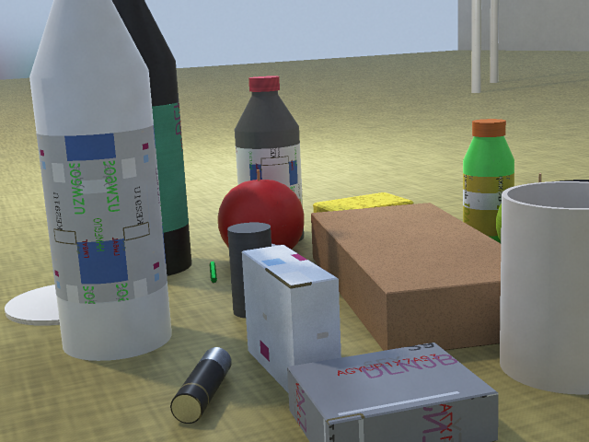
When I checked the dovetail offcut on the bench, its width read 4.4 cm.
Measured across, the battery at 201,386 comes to 1.7 cm.
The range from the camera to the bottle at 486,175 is 72.2 cm.
